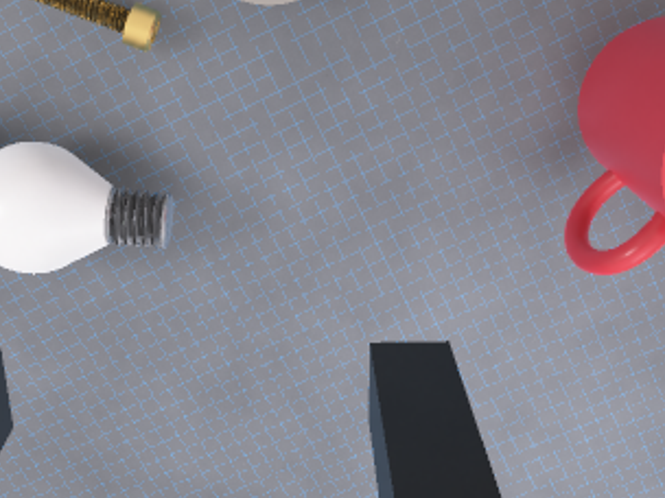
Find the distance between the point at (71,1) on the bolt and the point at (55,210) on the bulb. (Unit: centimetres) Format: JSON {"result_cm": 9}
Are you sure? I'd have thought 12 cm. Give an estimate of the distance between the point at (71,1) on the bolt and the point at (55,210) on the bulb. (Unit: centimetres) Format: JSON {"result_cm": 9}
